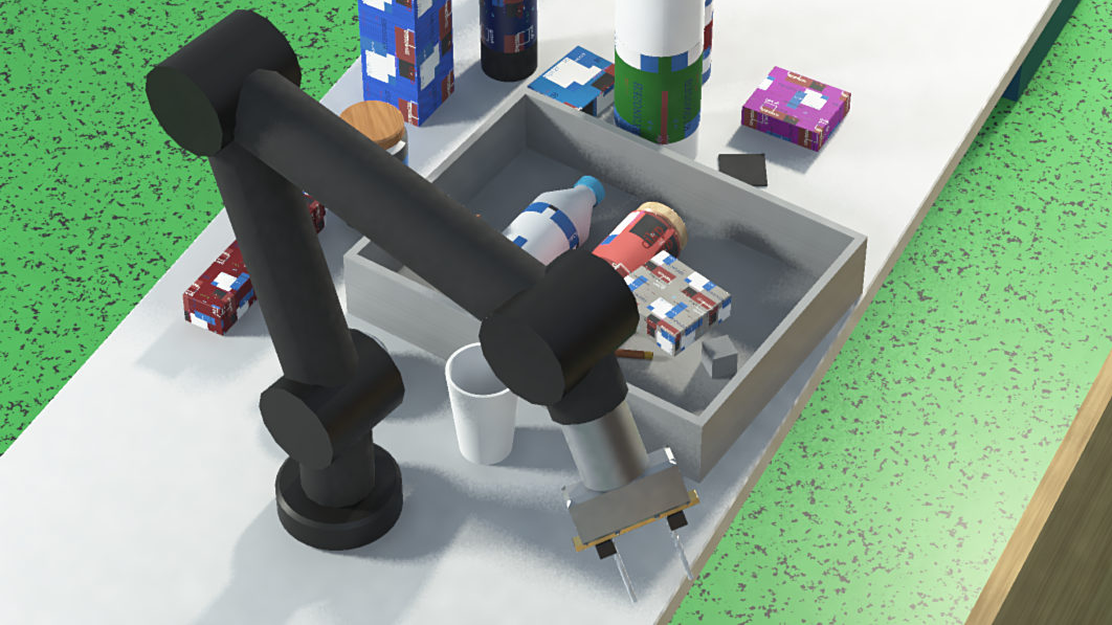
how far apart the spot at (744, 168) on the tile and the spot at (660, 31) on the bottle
0.21 m.
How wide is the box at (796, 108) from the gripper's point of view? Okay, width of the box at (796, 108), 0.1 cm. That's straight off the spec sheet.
It looks closer to 0.1 m, so I'd double-check that 0.1 cm.
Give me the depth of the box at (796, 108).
3.09 m.
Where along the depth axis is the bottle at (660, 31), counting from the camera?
2.92 m.
